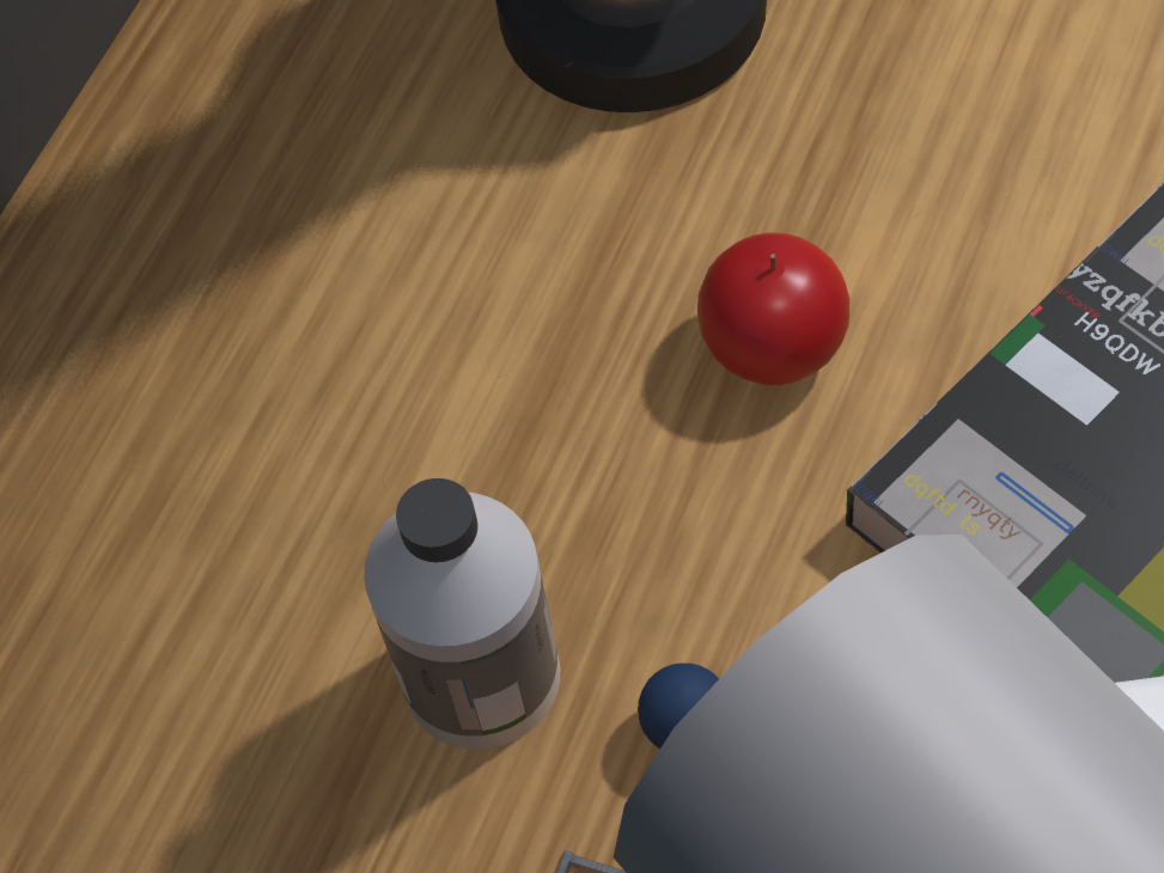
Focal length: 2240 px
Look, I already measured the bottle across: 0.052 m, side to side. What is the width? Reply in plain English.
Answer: Using the given value, 0.052 m.
